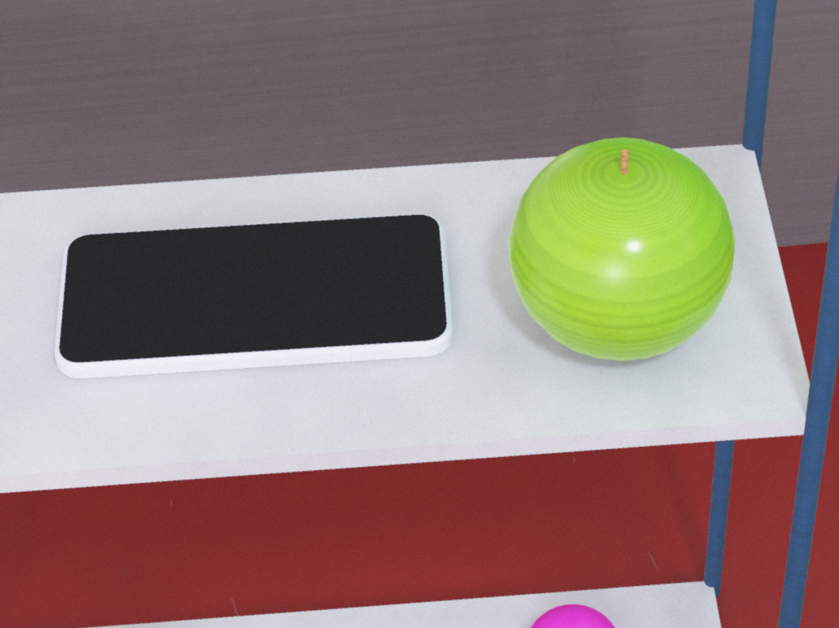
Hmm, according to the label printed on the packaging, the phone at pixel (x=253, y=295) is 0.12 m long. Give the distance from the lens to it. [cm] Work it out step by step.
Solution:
True size = 12.0 cm (given)
Opposite edges: (58, 307), (448, 283)
Size in the image = sqrt((448 - 58)^2 + (307 - 283)^2) = 391 px
Focal length: about 2220 px
Depth = focal length * true size / size in the image = 2220 * 12.0 / 391 = 68.1 cm
